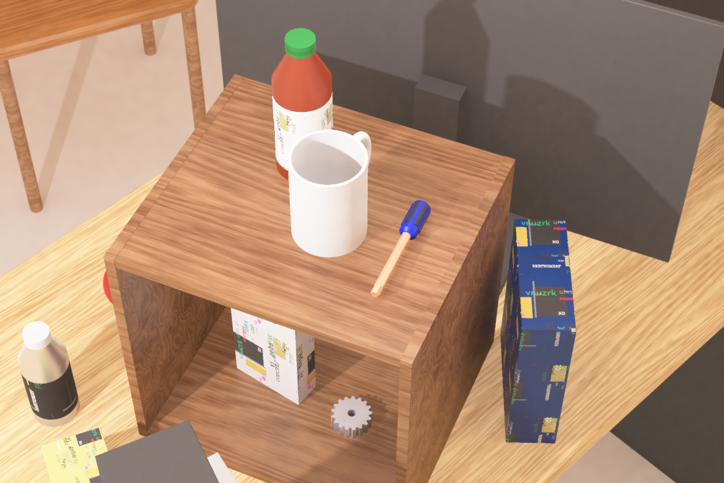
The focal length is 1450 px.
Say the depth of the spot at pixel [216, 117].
1.58 m from the camera.

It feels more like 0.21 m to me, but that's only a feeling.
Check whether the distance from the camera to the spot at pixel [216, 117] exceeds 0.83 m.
yes

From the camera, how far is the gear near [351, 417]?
Looks like 1.67 m.

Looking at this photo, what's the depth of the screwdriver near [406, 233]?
It's roughly 1.45 m from the lens.

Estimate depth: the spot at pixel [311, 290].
I'd say 1.42 m.

